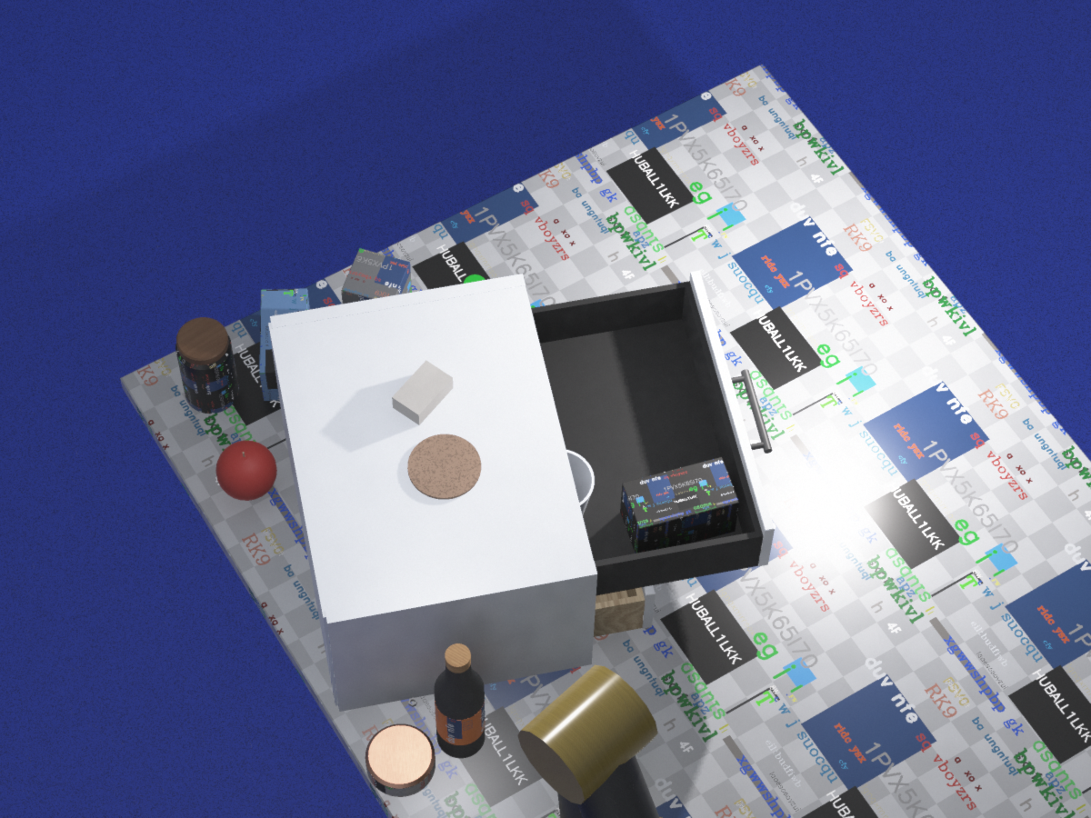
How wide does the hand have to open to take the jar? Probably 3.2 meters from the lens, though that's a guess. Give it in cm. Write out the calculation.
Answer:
Depth ≈ 335.0 cm
Endpoints: (180, 370), (234, 360)
Span in the image = √((234 - 180)² + (370 - 360)²) = 55 px
Focal length ≈ 2590 px
Actual span = depth · span in the image / focal length = 335.0 · 55 / 2590 = 7.1 cm
